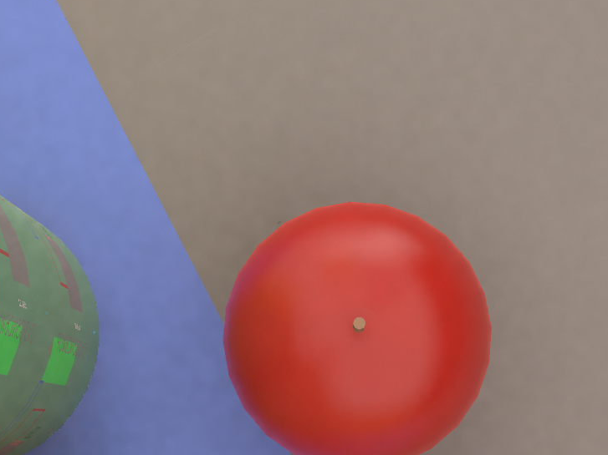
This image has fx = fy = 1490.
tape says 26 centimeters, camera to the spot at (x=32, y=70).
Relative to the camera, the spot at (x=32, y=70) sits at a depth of 26 centimeters.
